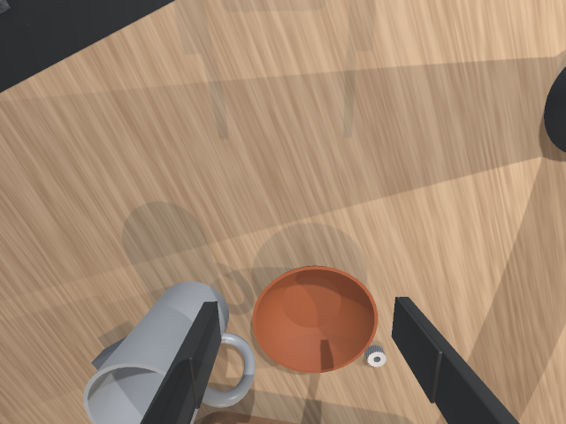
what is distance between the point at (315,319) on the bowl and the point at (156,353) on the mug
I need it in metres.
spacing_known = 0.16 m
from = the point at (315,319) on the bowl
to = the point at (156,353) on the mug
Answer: 0.16 m
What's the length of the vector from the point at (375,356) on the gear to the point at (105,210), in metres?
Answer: 0.33 m
